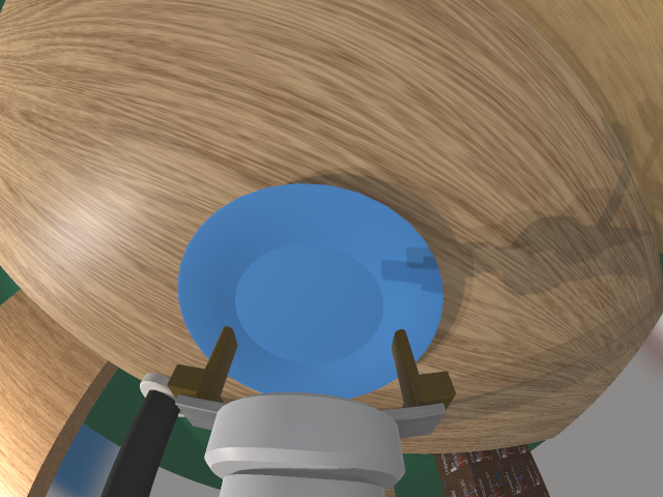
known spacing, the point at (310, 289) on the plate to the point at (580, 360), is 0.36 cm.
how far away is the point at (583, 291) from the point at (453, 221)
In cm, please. 27.4 cm
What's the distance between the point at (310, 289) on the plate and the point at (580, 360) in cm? I think there's been a mix-up: it looks like 56.4 cm, not 0.36 cm.
